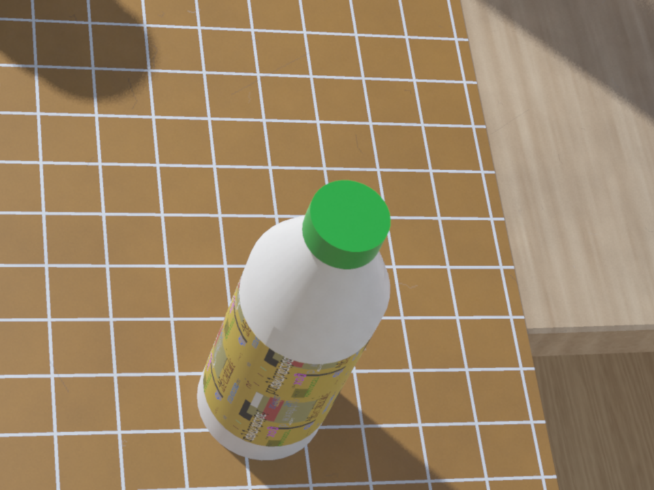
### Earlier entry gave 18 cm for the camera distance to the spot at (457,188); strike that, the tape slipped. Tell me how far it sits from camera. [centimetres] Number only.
82.4

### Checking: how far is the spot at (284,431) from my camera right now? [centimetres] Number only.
70.3

